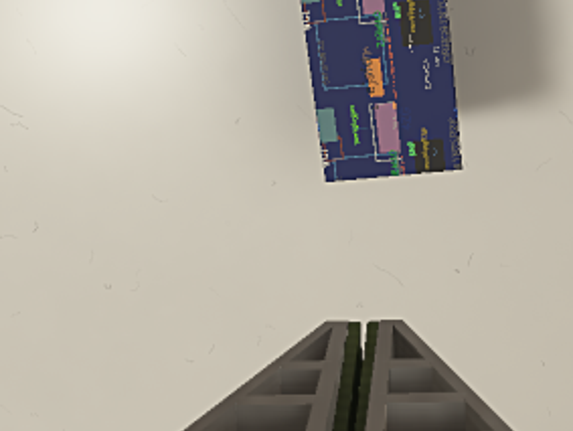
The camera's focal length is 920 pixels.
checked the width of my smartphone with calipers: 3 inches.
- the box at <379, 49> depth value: 14 inches
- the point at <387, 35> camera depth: 13 inches
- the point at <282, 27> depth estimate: 17 inches
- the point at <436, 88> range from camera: 14 inches
